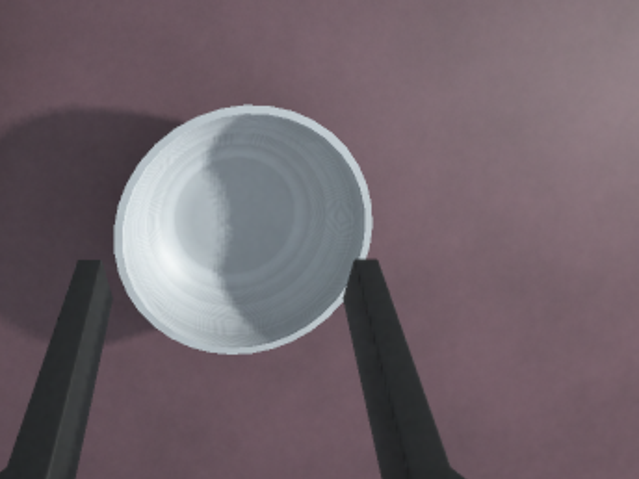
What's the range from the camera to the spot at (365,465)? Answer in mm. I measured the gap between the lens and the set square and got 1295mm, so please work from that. ~288mm
